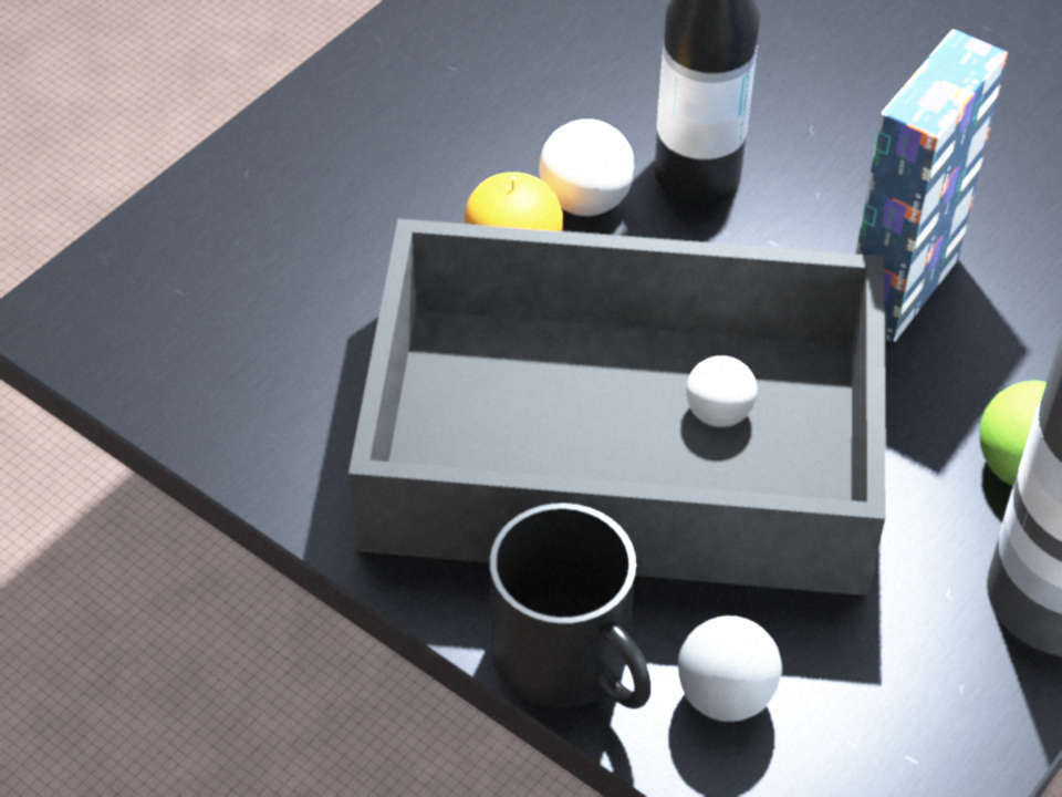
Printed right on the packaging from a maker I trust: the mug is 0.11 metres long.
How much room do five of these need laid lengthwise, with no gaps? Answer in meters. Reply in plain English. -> It works out to 0.55 metres.
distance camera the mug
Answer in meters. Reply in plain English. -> The mug has a depth from the camera of 1.19 metres.
